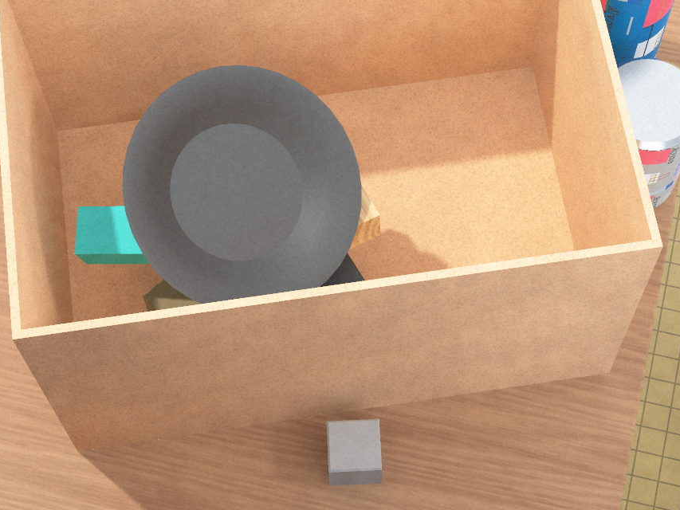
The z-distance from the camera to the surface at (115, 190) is 117 centimetres.
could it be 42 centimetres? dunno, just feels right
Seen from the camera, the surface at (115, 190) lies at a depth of 117 centimetres.
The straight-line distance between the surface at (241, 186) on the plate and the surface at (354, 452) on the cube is 20 centimetres.
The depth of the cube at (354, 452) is 105 centimetres.
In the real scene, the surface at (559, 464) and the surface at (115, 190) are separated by 39 centimetres, point to point.
